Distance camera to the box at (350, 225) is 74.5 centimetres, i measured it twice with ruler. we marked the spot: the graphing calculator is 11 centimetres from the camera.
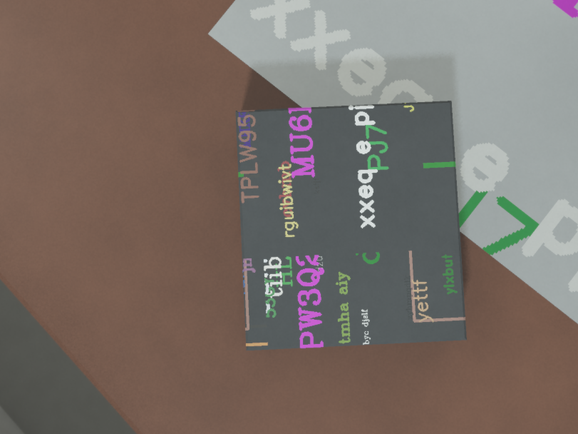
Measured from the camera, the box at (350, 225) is 74.5 centimetres away.
